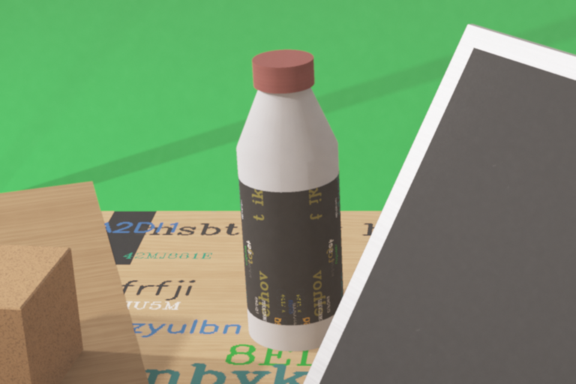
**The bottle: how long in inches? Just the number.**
6

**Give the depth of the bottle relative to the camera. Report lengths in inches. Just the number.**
25.4

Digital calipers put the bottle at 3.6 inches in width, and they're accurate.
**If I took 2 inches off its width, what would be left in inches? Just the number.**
1.6

